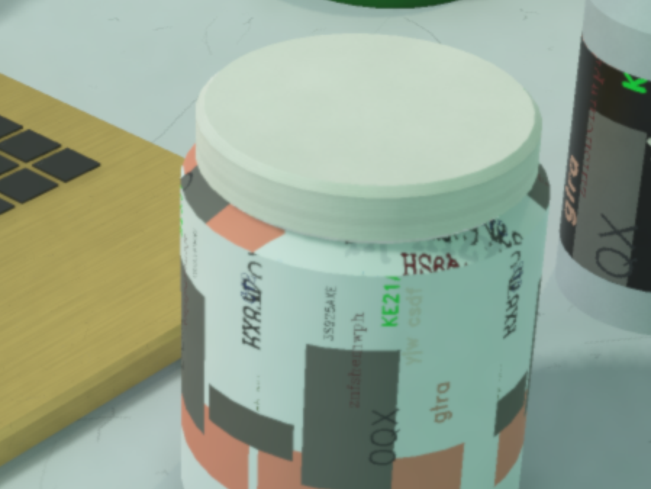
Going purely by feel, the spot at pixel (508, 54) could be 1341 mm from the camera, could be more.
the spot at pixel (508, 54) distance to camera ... 748 mm
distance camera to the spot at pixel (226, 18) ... 768 mm
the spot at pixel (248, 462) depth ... 467 mm
